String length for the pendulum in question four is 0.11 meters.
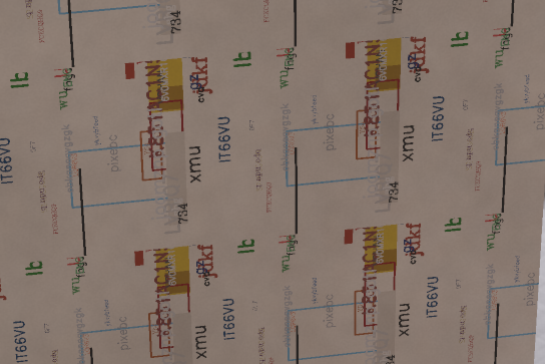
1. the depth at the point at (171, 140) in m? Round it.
I'd say 0.7 meters.
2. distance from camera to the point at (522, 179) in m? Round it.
Depth: 0.73 meters.
